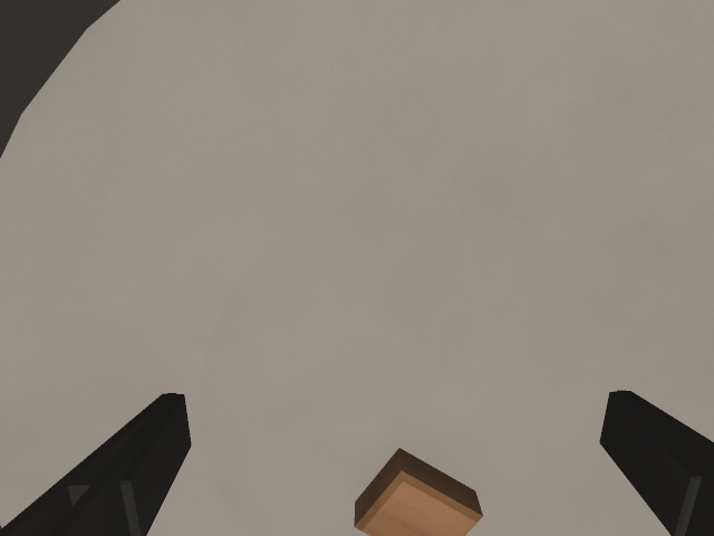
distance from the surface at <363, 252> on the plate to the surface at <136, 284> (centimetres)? From the surface at <363, 252> on the plate to the surface at <136, 284> it is 5.4 centimetres.
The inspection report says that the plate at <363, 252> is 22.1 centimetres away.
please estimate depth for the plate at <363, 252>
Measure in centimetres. Seen from the camera, the plate at <363, 252> lies at a depth of 22.1 centimetres.
